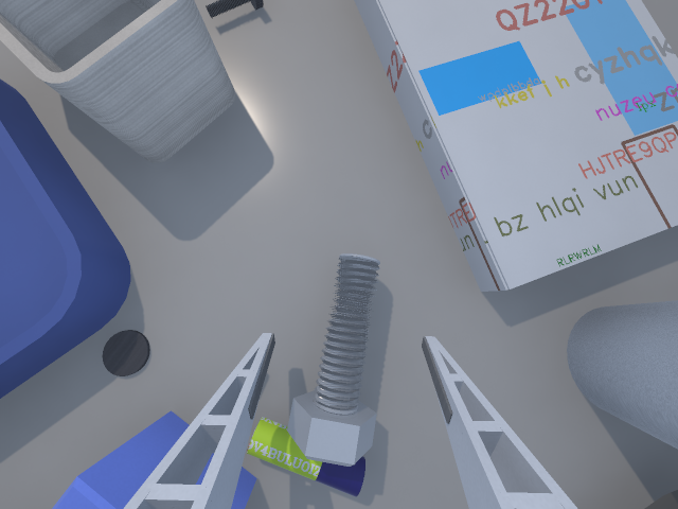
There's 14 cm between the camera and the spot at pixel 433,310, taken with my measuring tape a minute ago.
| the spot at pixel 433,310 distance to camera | 14 cm |
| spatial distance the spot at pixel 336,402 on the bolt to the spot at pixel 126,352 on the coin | 10 cm |
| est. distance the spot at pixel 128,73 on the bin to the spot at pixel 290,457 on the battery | 17 cm |
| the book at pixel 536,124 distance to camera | 14 cm |
